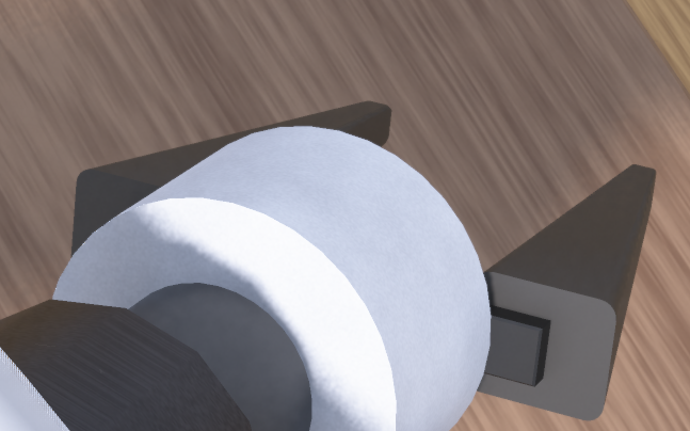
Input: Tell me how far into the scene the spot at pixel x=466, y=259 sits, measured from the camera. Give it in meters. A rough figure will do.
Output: It's roughly 0.6 m from the lens.
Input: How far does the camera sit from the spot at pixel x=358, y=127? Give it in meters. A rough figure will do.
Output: About 0.71 m.
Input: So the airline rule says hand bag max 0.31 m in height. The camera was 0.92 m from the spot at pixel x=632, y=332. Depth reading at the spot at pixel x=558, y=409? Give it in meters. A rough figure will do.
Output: 0.62 m from the camera.
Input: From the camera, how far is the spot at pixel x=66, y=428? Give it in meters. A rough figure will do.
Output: It's 0.49 m away.
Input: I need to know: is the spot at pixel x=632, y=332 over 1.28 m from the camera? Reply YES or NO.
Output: NO
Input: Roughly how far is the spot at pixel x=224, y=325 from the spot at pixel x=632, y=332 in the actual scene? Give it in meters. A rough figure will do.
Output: I get 0.38 m.
